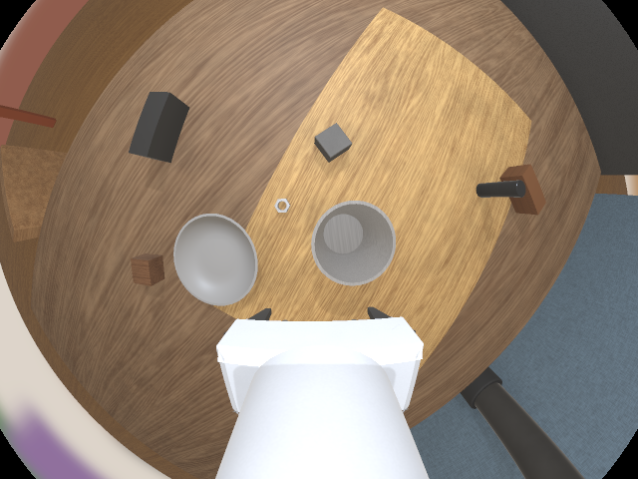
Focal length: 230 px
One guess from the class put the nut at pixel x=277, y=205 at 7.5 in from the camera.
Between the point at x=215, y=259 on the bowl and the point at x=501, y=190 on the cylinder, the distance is 14.9 in.
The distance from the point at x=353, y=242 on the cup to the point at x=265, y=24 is 13.8 in.
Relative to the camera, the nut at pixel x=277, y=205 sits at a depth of 10.5 in.
